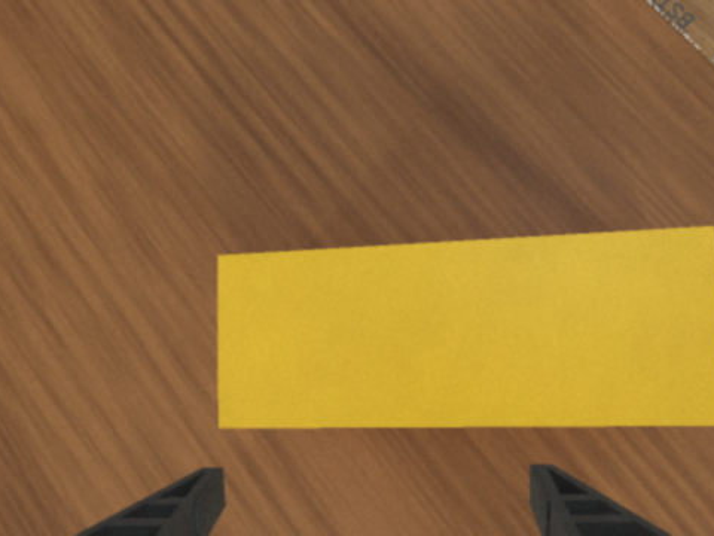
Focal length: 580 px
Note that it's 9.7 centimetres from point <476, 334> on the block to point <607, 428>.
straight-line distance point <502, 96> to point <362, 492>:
19.6 centimetres.
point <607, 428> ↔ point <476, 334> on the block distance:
9.7 centimetres.
